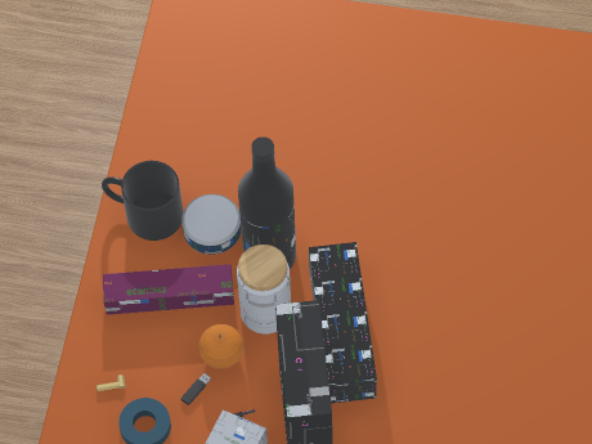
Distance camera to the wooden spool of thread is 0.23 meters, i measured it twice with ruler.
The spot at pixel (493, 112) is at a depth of 3 meters.
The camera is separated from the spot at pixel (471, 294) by 2.86 meters.
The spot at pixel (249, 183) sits 2.7 meters from the camera.
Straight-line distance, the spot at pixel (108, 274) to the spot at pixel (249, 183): 0.28 meters.
